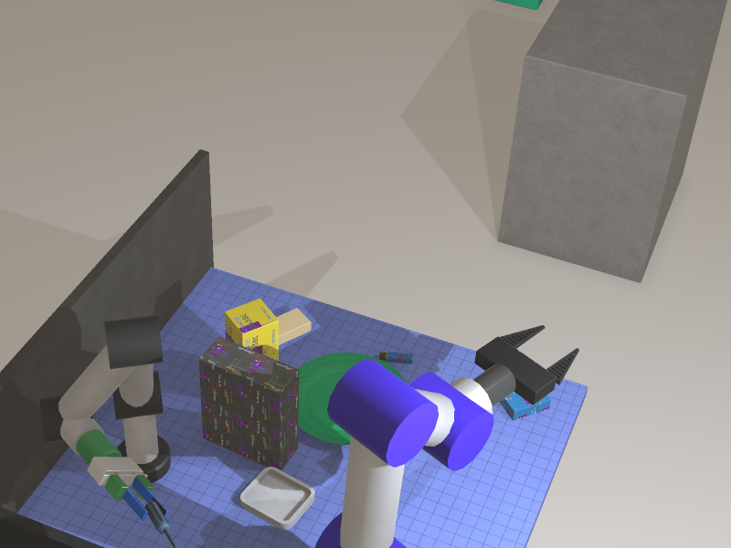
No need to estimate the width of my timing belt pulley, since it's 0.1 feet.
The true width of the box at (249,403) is 0.6 feet.
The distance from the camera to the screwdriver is 6.4 feet.
